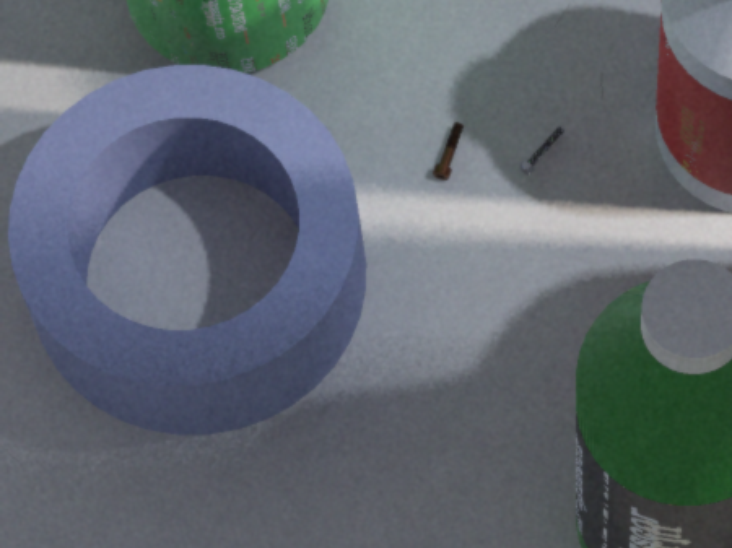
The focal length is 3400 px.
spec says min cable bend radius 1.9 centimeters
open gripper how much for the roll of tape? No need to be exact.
11 centimeters
